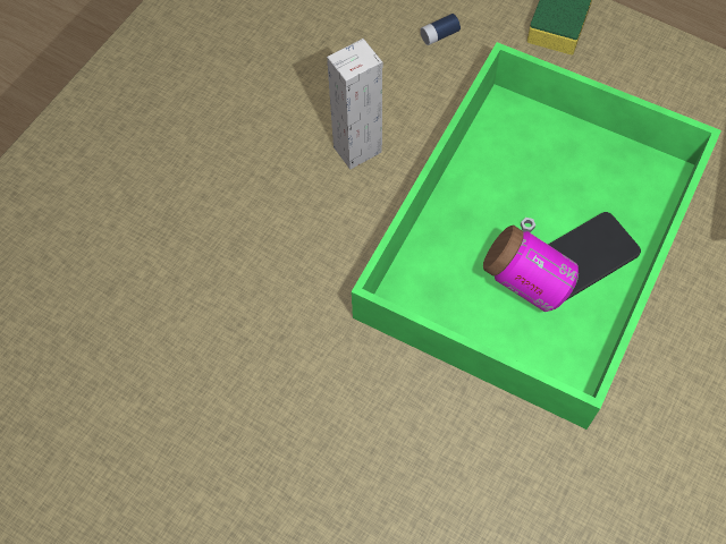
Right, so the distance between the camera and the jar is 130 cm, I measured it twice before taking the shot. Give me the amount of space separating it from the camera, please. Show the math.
Distance = 130.0 cm (from the question)
No estimate is needed, so the answer is 130.0 cm.
